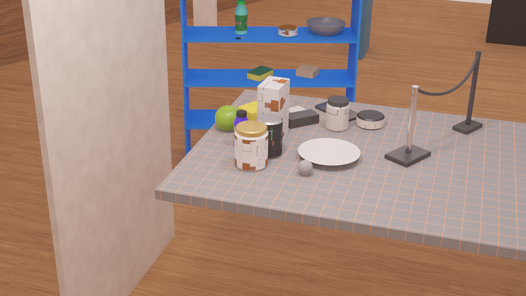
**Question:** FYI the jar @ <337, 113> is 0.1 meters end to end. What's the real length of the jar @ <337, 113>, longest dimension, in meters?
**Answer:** 0.1 meters

